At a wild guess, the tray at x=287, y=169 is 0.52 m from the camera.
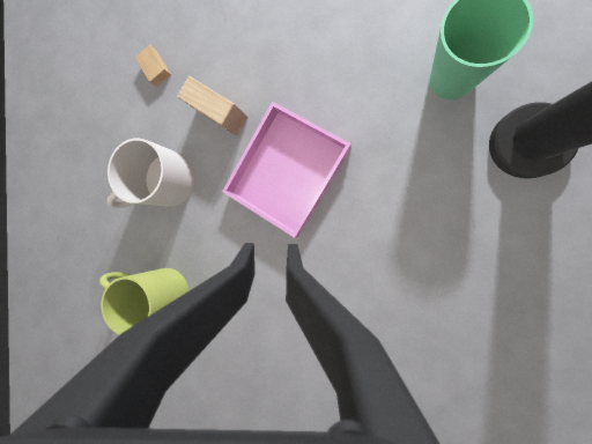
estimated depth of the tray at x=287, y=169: 0.433 m
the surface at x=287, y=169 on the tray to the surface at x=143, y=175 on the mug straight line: 0.243 m
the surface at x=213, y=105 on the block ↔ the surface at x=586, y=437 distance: 0.633 m
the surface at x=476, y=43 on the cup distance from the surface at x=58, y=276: 0.747 m
